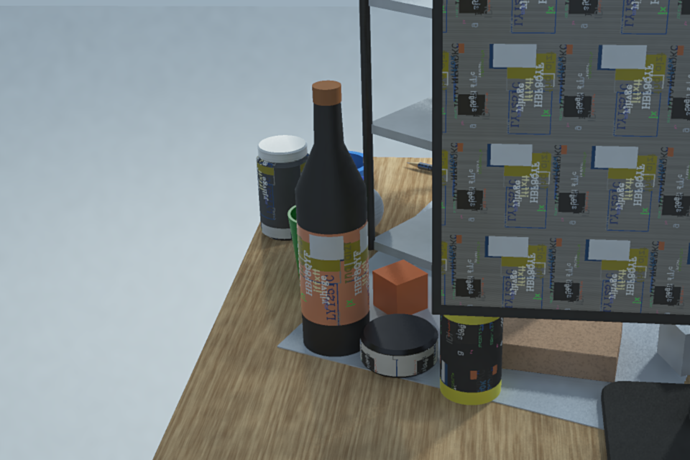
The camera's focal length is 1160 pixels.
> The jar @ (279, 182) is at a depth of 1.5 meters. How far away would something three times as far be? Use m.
4.5
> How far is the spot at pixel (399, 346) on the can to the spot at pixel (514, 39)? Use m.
0.39
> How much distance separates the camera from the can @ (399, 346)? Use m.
1.224
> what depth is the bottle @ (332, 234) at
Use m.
1.209
